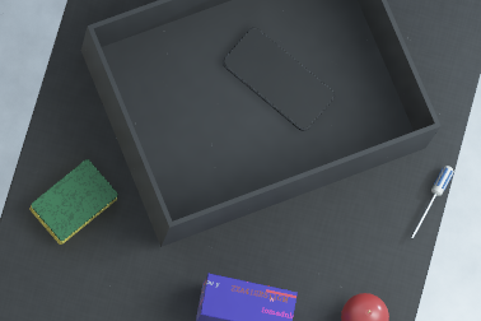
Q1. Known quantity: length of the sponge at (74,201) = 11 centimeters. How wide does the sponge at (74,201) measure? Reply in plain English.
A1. Width-wise, the sponge at (74,201) comes in at 7 centimeters.

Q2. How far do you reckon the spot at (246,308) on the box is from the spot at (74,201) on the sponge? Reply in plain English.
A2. A string stretched from the spot at (246,308) on the box to the spot at (74,201) on the sponge would measure 28 centimeters.

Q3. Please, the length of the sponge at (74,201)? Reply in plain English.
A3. The overall length of the sponge at (74,201) works out to 11 centimeters.

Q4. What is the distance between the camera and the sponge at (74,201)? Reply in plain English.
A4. Seen from the camera, the sponge at (74,201) lies at a depth of 442 centimeters.

